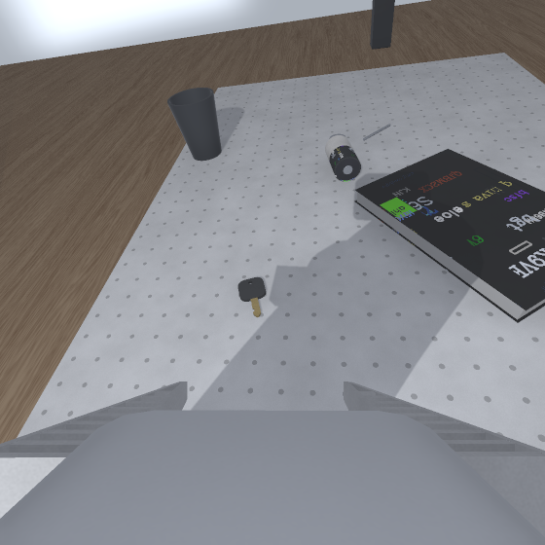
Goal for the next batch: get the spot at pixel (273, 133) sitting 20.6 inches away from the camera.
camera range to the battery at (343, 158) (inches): 15.8
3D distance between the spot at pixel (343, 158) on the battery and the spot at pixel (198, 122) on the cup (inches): 8.4
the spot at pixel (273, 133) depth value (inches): 21.6
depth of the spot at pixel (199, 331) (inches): 11.7
